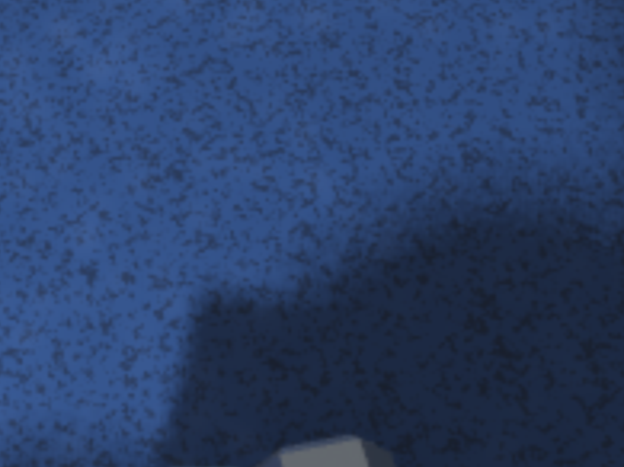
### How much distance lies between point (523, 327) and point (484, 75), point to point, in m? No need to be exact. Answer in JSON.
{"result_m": 0.05}

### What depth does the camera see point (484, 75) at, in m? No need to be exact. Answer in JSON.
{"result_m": 0.2}

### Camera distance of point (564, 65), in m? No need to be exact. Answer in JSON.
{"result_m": 0.2}

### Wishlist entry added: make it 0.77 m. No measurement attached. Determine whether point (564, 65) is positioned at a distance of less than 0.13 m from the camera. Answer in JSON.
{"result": false}

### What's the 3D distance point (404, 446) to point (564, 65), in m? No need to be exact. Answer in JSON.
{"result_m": 0.08}

